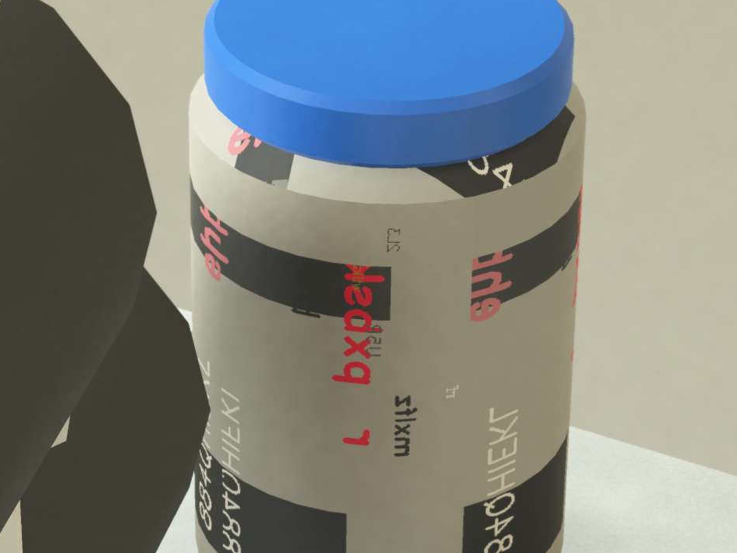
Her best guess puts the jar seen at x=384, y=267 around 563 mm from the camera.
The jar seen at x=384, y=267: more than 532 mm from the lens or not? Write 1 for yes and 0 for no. 1
